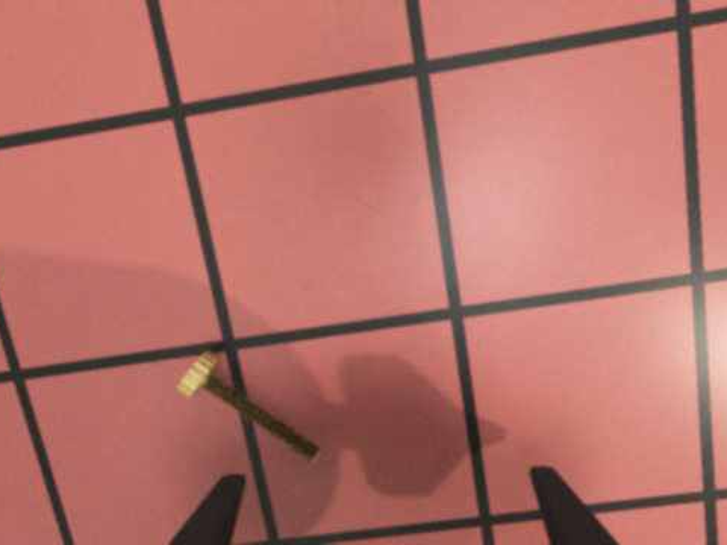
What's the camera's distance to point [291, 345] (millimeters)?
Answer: 136 millimeters
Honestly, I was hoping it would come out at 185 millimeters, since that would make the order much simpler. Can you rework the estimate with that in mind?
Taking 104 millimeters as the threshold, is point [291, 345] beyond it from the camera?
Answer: yes
